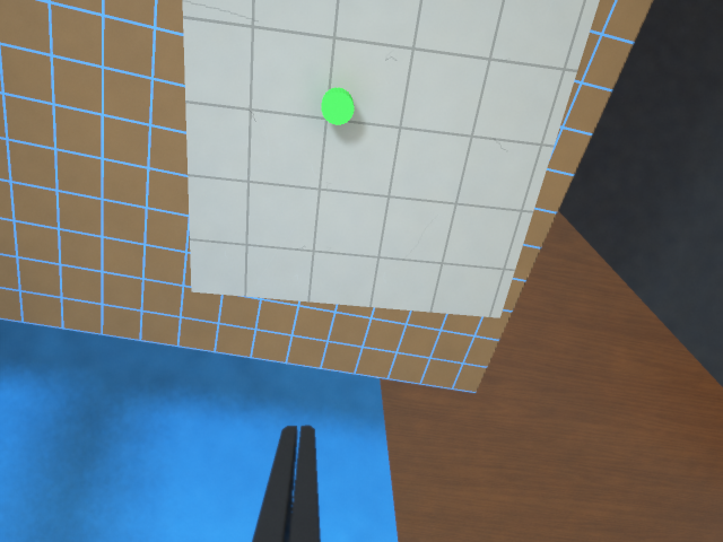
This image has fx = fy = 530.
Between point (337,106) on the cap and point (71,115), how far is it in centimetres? 17.3 centimeters
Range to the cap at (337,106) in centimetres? 33.5 centimeters
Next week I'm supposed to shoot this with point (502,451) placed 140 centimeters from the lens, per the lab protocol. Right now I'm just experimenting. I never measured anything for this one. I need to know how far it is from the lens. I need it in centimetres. 141.5 centimeters
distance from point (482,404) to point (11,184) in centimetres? 117.5 centimeters
